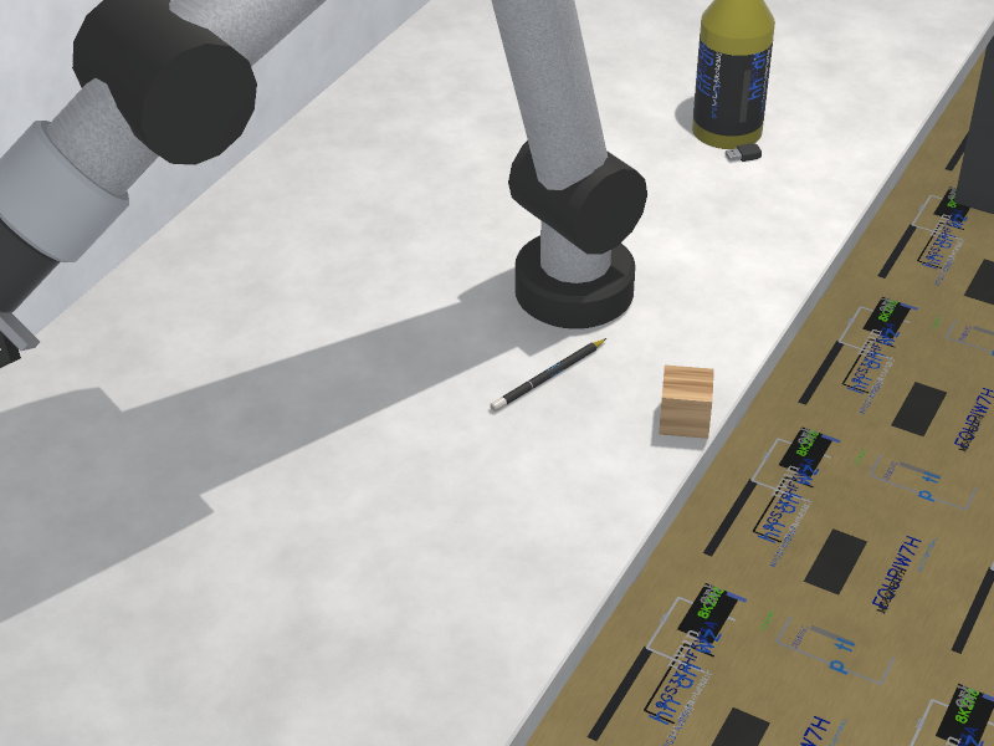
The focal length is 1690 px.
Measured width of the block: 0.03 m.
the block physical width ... 0.03 m
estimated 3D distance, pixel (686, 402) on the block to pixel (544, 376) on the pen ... 0.1 m
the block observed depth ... 1.03 m
